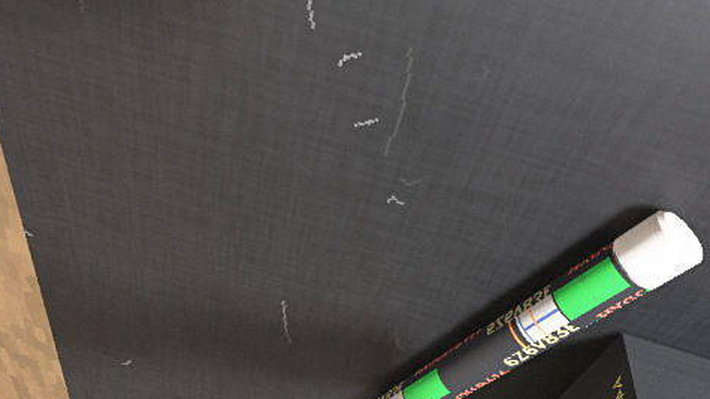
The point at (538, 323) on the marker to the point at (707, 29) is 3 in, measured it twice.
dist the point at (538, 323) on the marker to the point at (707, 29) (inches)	3
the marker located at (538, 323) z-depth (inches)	6
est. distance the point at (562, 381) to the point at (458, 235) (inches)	3
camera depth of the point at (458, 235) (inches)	6
